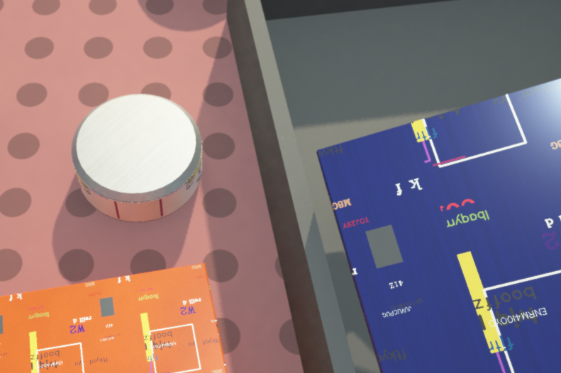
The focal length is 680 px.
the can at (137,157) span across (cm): 8
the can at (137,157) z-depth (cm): 43
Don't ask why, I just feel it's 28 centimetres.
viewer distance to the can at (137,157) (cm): 43
